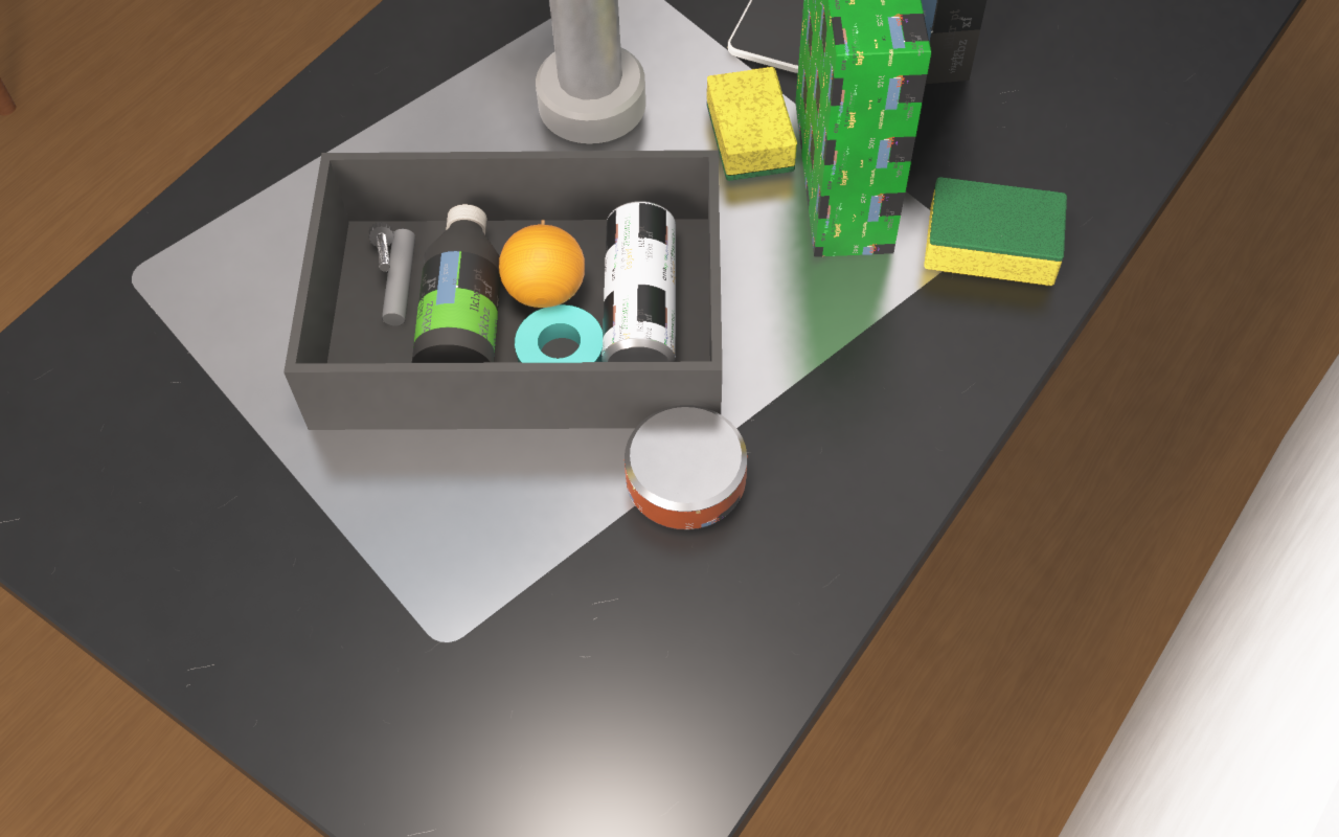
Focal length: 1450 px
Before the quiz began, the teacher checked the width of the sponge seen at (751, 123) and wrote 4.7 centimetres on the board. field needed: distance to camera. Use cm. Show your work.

Physical size = 4.7 cm (from the question)
Endpoints: (714, 132), (787, 114)
Size in pixels = √((787 - 714)² + (132 - 114)²) = 75 px
Depth = focal length · physical size / size in pixels = 1450 · 4.7 / 75 = 90.9 cm
